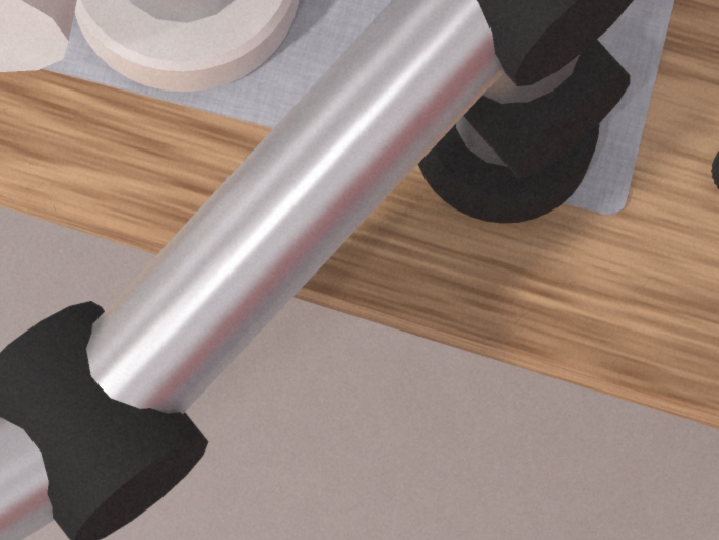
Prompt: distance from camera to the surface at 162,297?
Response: 845 mm.

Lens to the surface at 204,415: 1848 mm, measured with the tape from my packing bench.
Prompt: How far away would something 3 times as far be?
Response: 5544 mm.

